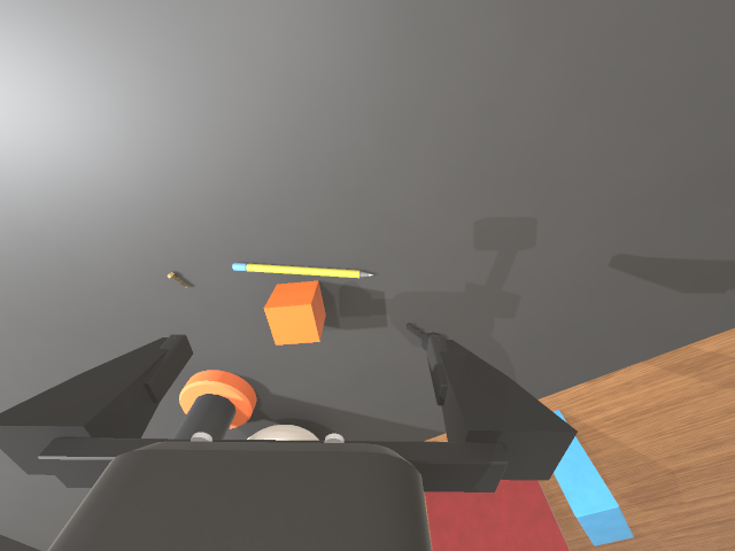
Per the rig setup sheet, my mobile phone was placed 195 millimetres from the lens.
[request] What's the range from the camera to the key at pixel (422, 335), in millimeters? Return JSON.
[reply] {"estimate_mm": 342}
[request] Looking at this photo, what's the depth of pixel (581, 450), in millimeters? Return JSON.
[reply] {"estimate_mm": 1239}
